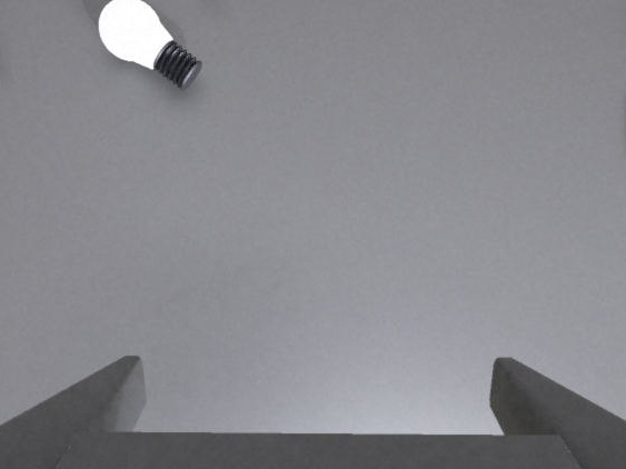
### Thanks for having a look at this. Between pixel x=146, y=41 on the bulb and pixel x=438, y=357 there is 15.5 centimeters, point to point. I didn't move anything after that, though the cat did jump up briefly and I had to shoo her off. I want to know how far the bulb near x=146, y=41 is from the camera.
16.6 centimeters

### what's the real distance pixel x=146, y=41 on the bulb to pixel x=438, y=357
15.5 centimeters

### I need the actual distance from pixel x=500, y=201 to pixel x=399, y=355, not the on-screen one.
7.6 centimeters

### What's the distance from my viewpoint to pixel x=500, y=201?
21.3 centimeters

